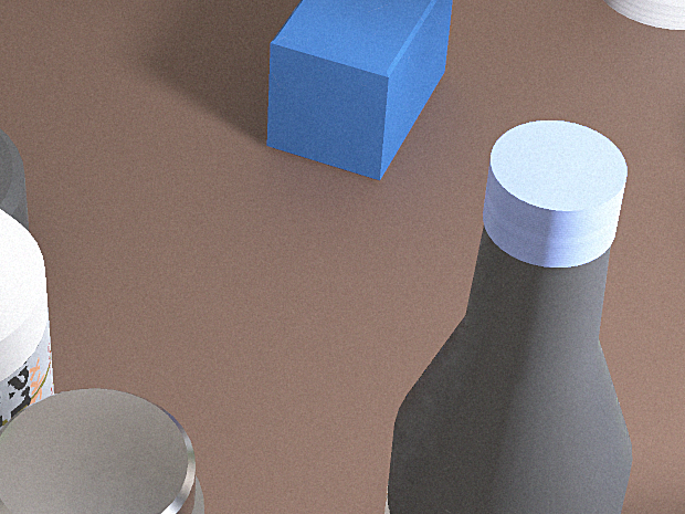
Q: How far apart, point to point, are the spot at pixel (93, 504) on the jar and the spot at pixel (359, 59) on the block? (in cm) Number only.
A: 27.2
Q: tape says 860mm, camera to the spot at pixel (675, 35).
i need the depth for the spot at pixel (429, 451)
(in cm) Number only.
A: 49
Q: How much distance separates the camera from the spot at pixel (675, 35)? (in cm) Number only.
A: 86
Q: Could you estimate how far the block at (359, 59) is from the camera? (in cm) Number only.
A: 75
